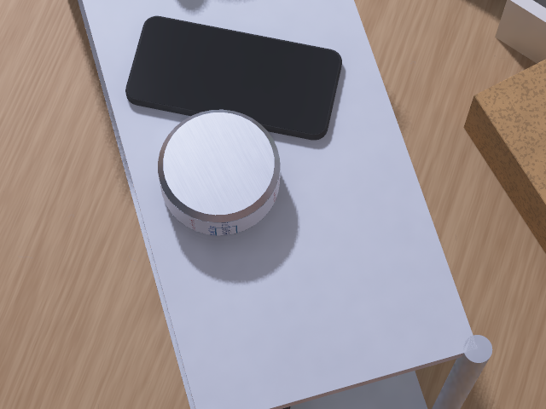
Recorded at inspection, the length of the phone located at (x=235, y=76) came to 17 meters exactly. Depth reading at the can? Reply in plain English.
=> 0.971 meters.
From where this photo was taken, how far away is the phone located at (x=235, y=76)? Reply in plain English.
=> 1.027 meters from the camera.
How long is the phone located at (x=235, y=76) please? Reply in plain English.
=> About 0.15 meters, going by the photo. Is 17 meters a typo?
